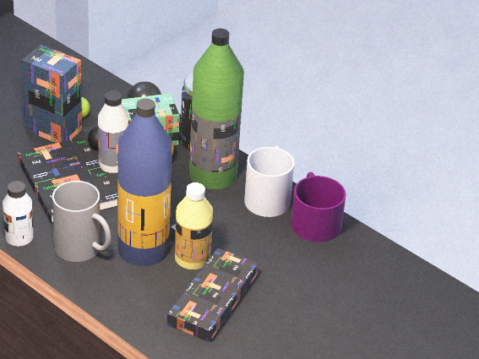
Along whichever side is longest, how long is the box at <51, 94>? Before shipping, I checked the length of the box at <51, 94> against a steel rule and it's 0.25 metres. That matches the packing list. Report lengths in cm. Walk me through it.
True span: about 25.0 cm, as given
Answer: 25.0 cm
